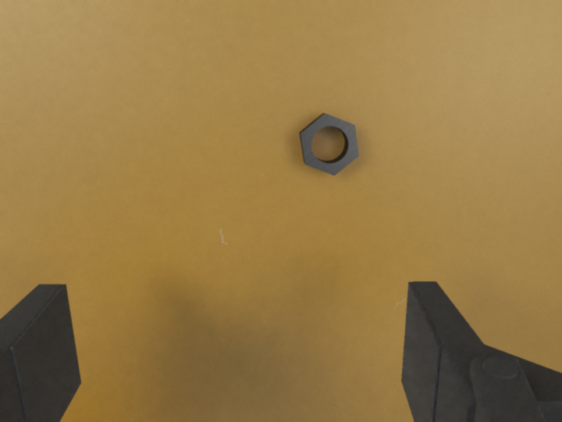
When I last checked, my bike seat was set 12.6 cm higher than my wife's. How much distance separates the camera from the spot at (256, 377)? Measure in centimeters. The spot at (256, 377) has a depth from the camera of 14.8 cm.
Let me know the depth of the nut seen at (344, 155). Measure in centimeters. The z-distance from the camera to the nut seen at (344, 155) is 13.1 cm.
